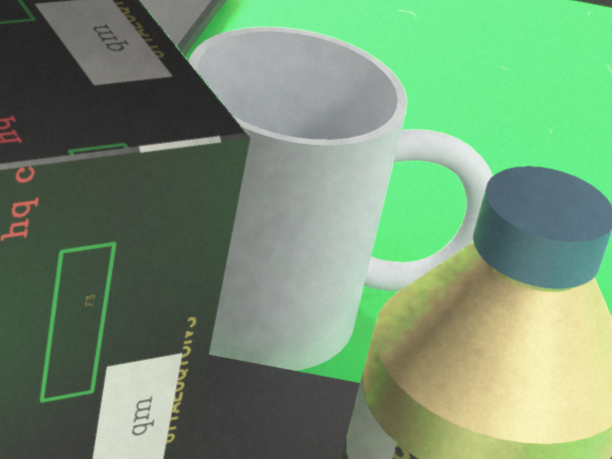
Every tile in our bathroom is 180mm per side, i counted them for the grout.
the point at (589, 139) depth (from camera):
802mm.
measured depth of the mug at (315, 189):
605mm.
